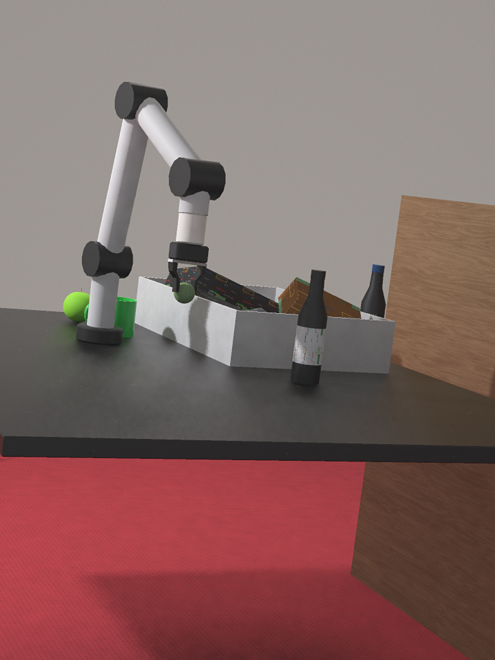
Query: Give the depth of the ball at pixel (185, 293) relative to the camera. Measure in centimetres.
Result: about 239 centimetres
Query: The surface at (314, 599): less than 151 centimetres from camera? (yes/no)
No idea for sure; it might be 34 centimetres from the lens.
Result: no
